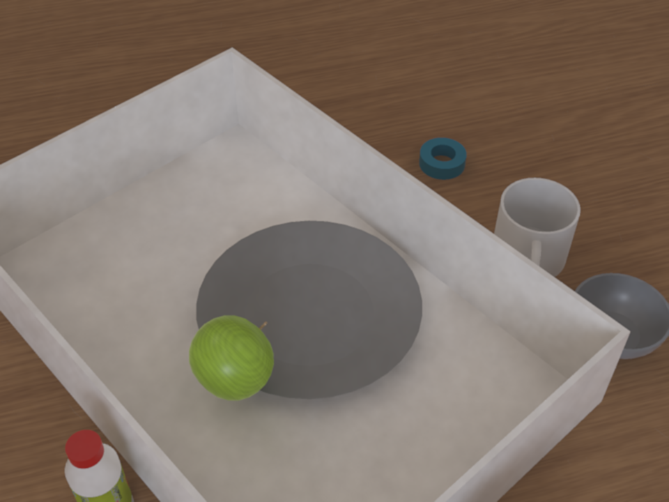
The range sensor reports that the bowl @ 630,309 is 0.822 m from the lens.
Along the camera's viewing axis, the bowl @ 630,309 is 0.822 m out.
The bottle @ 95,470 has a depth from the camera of 0.631 m.
